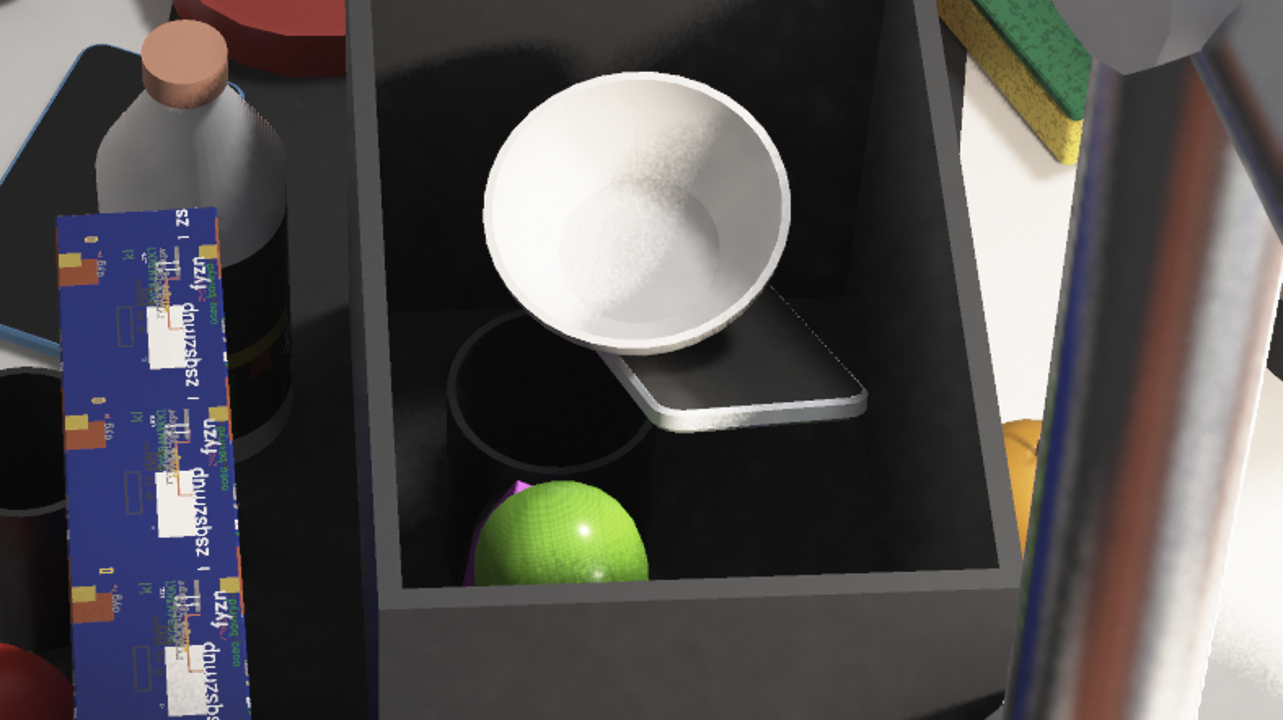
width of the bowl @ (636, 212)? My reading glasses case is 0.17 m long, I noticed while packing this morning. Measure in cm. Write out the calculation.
Depth ≈ 150.5 cm
Edges: (484, 213), (789, 213)
Size in pixels = 789 - 484 = 305 px
Focal length ≈ 4340 px
Actual size = depth · size in pixels / focal length = 150.5 · 305 / 4340 = 10.6 cm
